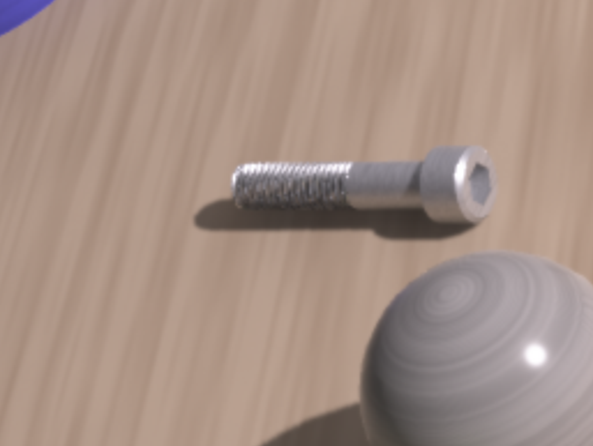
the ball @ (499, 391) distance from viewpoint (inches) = 16.7
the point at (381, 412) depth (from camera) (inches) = 17.1
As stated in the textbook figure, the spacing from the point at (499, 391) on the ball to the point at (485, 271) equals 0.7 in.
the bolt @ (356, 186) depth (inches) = 19.1
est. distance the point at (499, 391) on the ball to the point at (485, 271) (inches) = 0.7
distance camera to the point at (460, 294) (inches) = 16.1
